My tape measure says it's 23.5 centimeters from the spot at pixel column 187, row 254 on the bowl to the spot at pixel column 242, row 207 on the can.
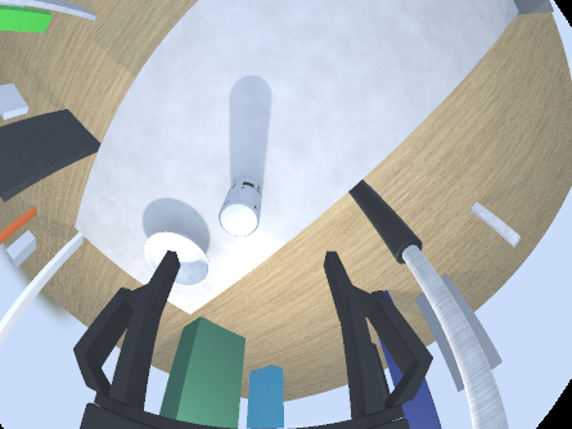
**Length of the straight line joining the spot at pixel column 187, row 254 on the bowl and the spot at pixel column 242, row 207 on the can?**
I get 23.5 centimeters.

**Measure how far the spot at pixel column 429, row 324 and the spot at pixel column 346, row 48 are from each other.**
It comes to 194.3 centimeters.

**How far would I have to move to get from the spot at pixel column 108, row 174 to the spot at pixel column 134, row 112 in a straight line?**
I get 14 centimeters.

